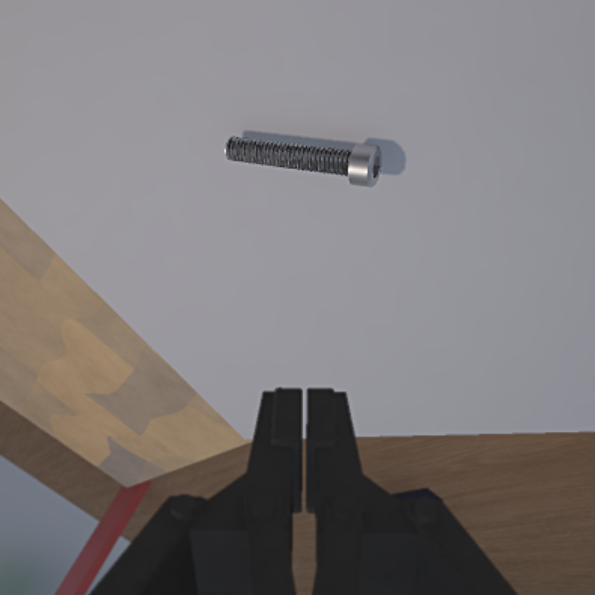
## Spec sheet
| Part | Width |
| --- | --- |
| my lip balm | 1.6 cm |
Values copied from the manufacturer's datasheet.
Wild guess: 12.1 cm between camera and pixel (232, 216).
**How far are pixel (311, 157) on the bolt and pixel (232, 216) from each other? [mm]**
84

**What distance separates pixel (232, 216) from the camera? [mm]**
355

